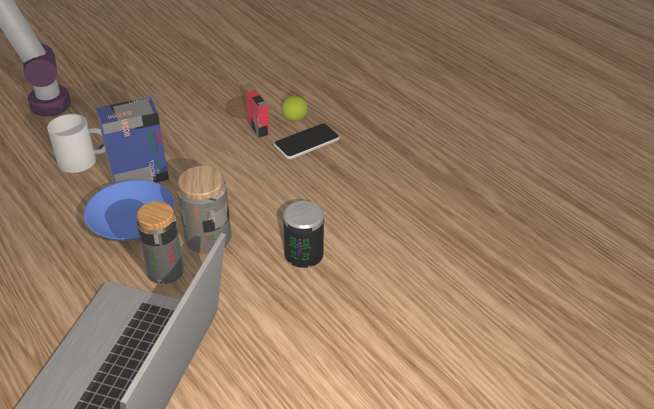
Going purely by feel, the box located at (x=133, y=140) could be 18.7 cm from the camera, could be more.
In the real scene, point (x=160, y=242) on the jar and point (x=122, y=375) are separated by 22.8 cm, point to point.
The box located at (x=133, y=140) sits 145.2 cm from the camera.
